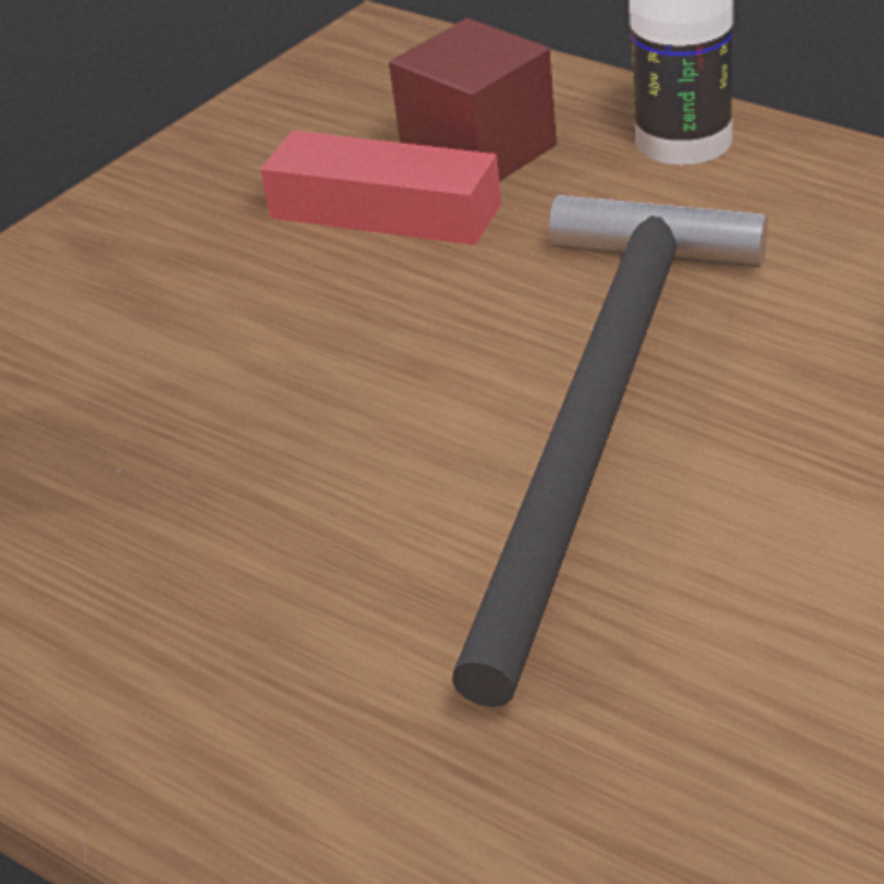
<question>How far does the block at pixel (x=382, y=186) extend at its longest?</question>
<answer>Roughly 127 mm.</answer>
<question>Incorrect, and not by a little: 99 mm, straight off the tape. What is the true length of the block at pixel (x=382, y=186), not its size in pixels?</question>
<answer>It's 99 mm long.</answer>
